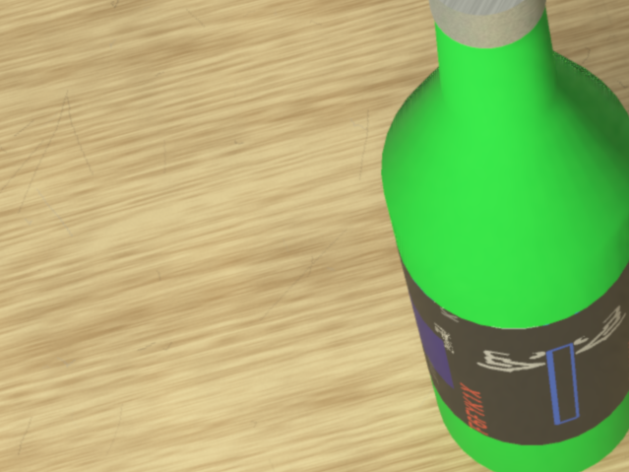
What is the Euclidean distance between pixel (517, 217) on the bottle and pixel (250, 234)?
25.4 centimetres

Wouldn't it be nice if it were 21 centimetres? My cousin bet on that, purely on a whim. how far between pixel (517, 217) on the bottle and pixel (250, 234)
25.4 centimetres

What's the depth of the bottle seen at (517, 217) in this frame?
63.9 centimetres

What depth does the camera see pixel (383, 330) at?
85.6 centimetres

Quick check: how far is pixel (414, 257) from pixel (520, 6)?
13 centimetres

